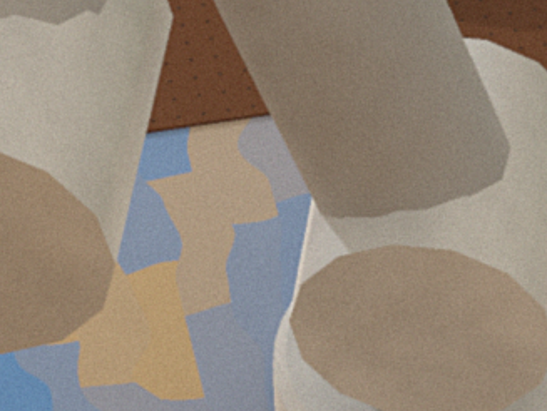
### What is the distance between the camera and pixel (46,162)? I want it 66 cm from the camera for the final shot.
about 99 cm

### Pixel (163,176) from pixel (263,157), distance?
about 3 cm

